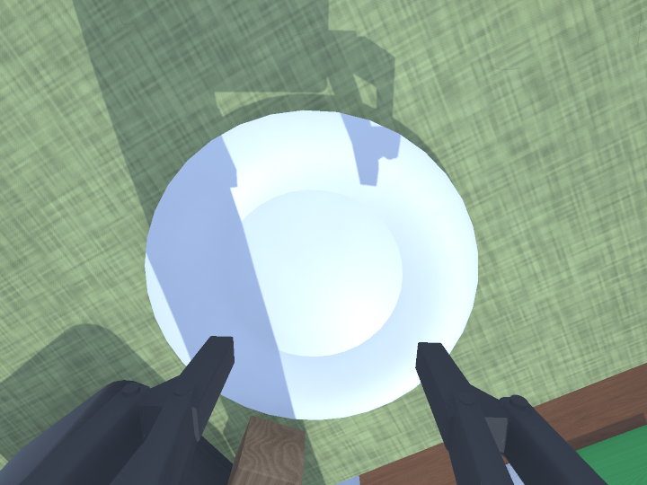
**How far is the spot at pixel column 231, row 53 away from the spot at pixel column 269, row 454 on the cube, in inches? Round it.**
10

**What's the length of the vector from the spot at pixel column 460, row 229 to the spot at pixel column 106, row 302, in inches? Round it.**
10

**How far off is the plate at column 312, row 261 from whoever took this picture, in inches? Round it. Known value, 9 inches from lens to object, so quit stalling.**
9

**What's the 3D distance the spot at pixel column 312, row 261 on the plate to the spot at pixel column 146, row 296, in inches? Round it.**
5

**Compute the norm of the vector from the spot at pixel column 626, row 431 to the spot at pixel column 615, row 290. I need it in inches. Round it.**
60

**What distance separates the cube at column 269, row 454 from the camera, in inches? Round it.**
10

